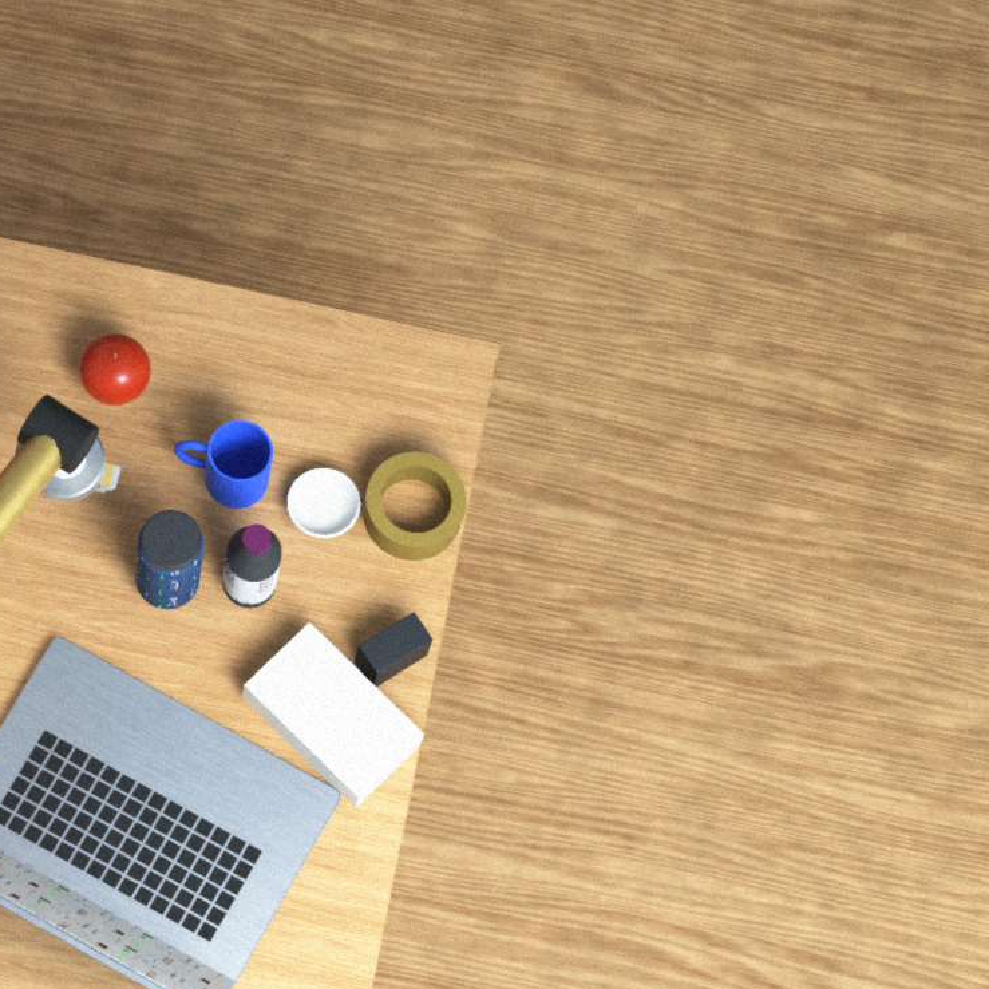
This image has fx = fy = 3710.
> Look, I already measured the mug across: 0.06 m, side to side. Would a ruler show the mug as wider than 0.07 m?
no
